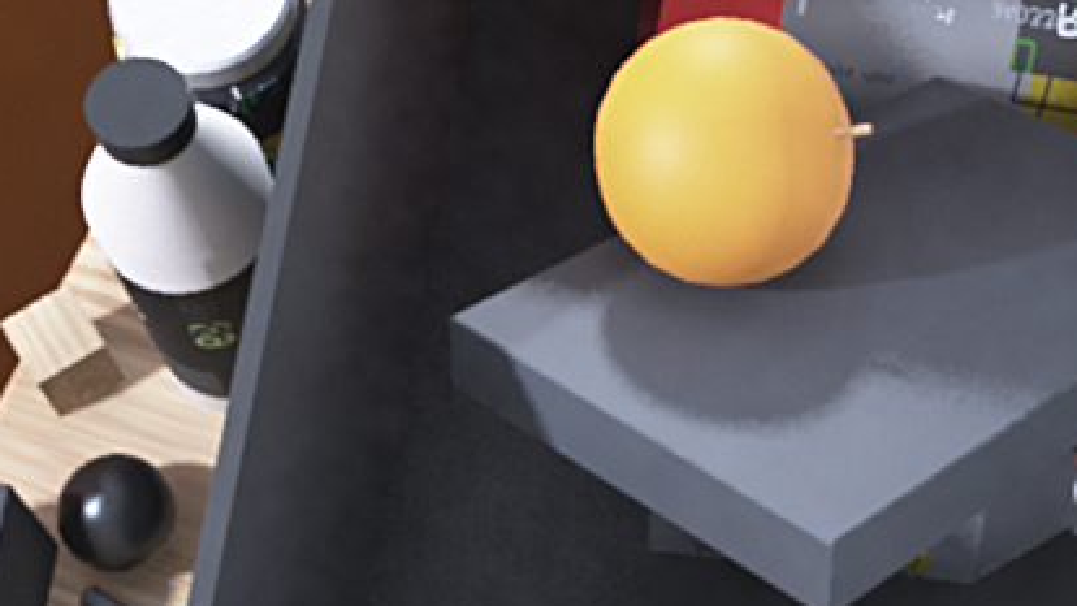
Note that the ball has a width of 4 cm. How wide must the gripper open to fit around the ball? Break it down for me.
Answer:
Real span = 4.0 cm (as stated)
So the width is 4.0 cm.
